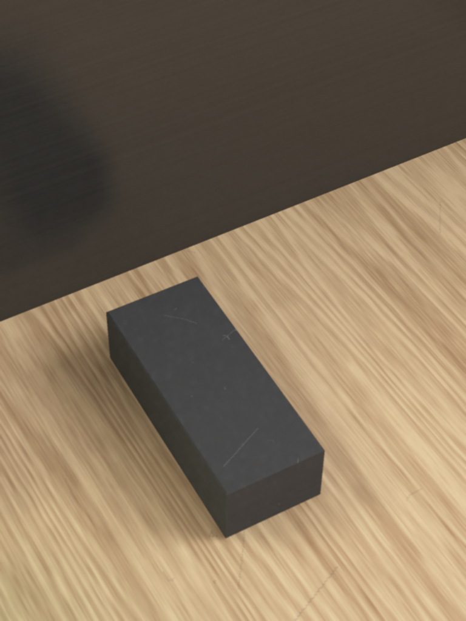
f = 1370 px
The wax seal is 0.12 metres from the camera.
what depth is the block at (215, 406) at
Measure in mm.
481 mm
